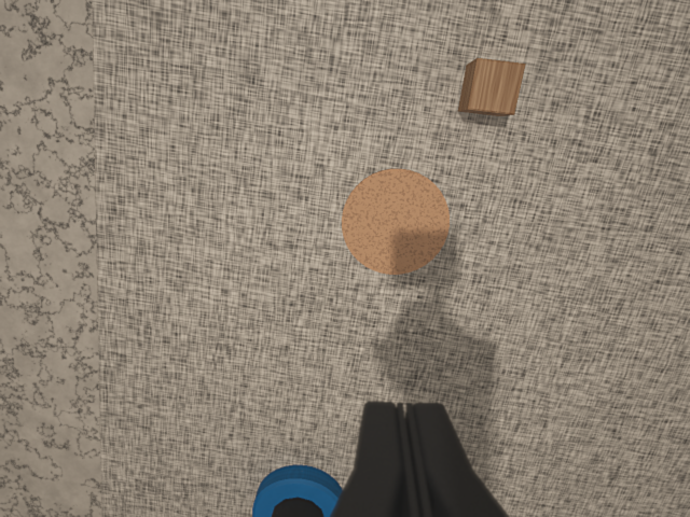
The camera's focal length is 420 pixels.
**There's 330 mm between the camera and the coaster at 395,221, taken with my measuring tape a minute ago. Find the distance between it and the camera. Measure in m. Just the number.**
0.33

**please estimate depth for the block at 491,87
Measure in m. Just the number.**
0.274

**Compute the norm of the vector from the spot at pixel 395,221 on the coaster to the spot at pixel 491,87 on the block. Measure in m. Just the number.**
0.115

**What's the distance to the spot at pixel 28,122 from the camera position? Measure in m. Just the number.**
1.026

